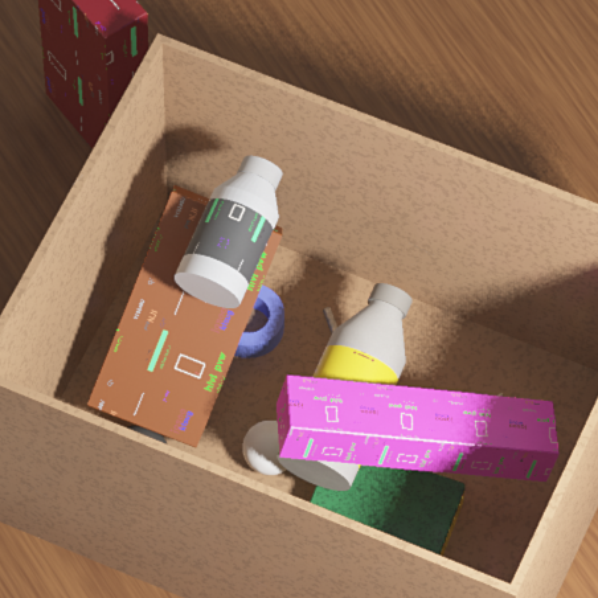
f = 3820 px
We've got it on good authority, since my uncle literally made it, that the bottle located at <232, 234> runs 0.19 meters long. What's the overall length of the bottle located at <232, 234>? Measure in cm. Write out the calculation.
True size = 19.0 cm (from the question)
There's nothing to calculate: the length is 19.0 cm.
